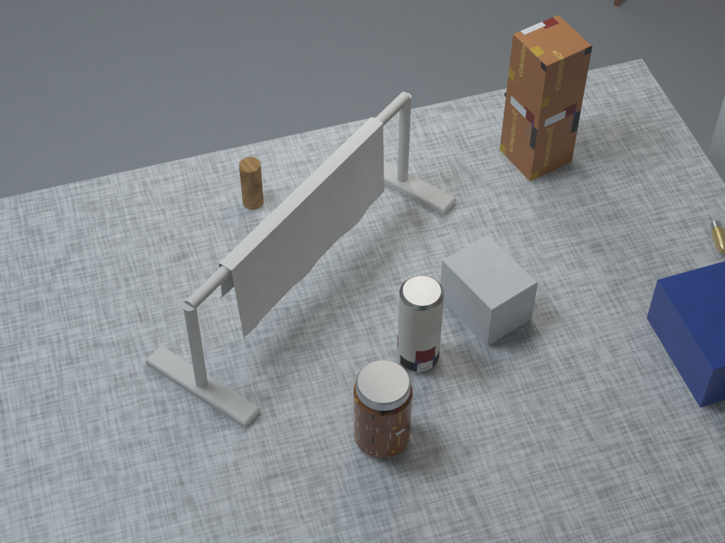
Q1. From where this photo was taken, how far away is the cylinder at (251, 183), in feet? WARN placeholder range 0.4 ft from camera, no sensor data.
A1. Around 5.9 ft.

